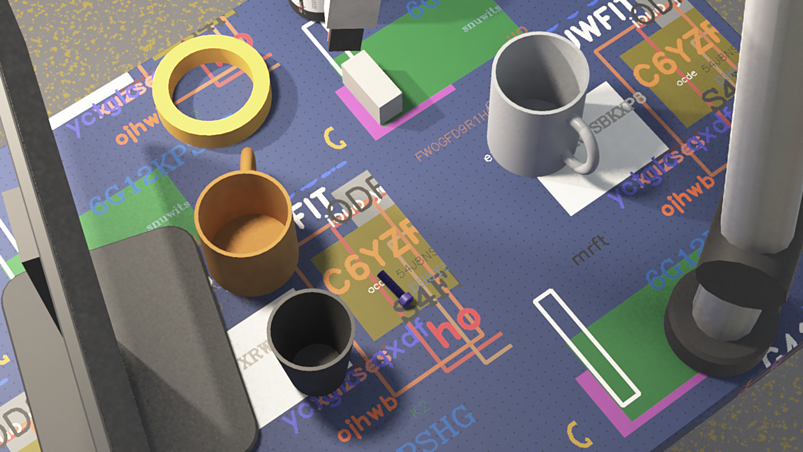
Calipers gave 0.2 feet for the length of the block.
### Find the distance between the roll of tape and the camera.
4.3 feet

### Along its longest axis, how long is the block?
0.2 feet

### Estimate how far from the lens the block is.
4.2 feet

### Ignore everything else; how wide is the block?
0.1 feet

